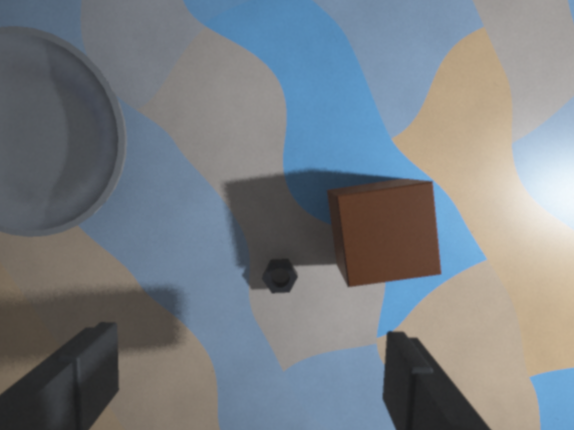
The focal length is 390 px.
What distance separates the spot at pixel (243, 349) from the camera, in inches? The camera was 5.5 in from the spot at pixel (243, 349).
5.5 in
